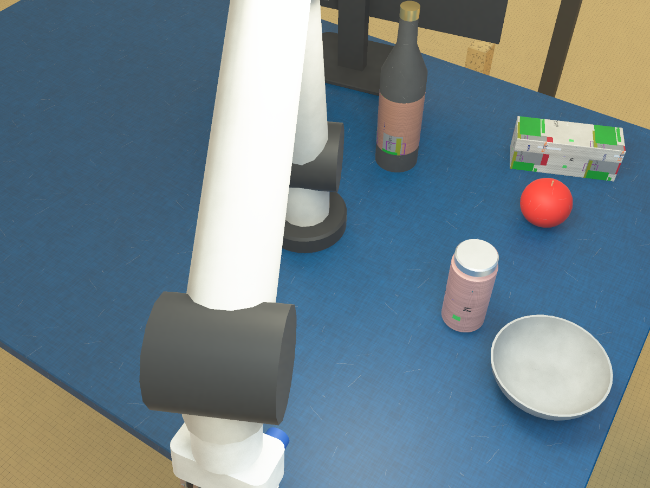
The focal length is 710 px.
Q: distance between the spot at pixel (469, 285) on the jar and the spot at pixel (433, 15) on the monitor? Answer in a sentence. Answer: The vector from the spot at pixel (469, 285) on the jar to the spot at pixel (433, 15) on the monitor has a length of 0.62 m.
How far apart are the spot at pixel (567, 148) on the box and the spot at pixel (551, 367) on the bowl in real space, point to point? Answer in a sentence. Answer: The straight-line distance between the spot at pixel (567, 148) on the box and the spot at pixel (551, 367) on the bowl is 0.415 m.
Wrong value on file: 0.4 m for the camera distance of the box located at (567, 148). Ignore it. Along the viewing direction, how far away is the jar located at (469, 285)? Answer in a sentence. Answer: The depth of the jar located at (469, 285) is 0.954 m.
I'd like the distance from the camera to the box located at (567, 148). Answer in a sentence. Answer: The distance from the camera to the box located at (567, 148) is 1.221 m.
